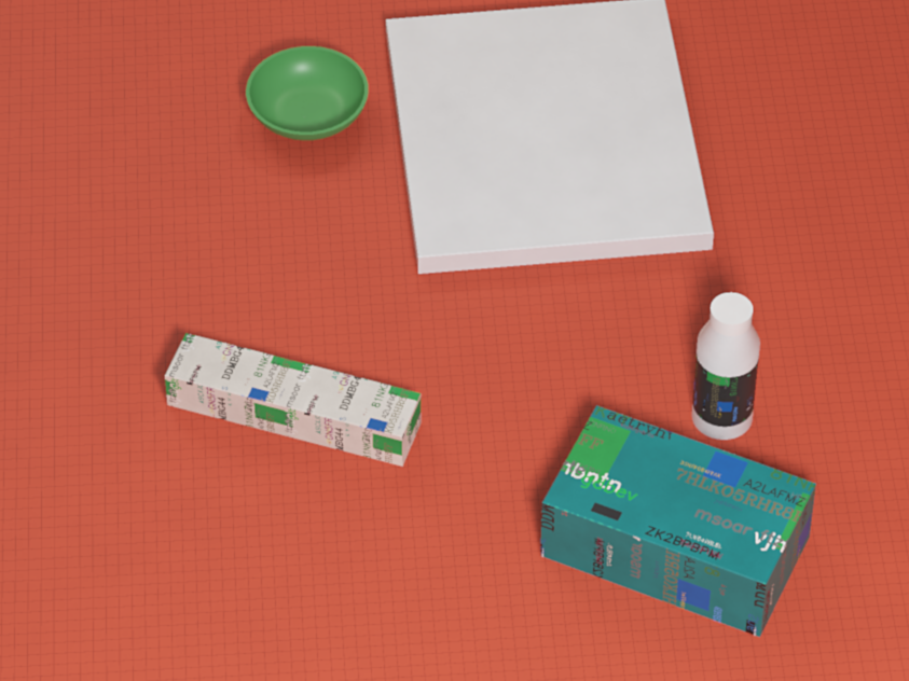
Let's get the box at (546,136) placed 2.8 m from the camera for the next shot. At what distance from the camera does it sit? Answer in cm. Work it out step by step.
Actual size ≈ 22.8 cm
Edges: (402, 146), (689, 122)
Size in pixels = sqrt((689 - 402)^2 + (146 - 122)^2) = 288 px
Focal length ≈ 3560 px
Distance from the camera = focal length * actual size / size in pixels = 3560 * 22.8 / 288 = 281.8 cm
